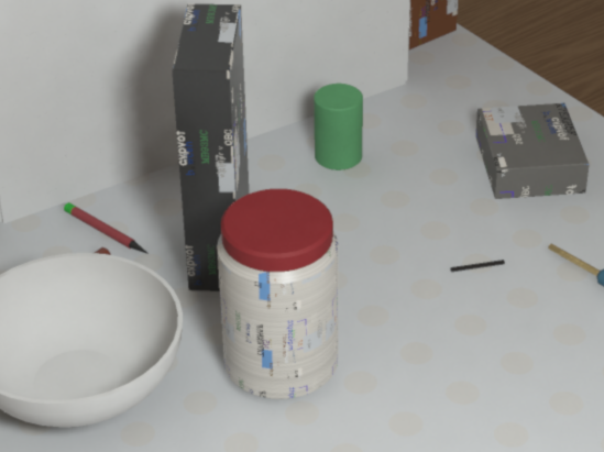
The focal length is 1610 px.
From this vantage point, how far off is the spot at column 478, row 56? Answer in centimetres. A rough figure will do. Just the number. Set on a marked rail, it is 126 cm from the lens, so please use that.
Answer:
126
